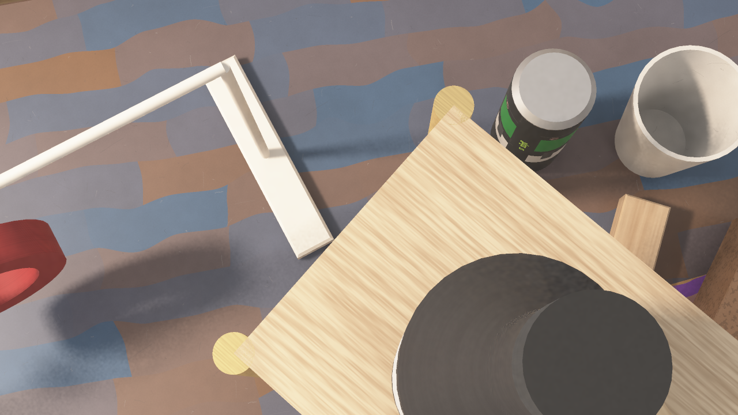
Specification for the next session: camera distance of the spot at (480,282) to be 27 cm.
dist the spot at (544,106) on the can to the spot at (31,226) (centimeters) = 32.4
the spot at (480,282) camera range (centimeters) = 30.2
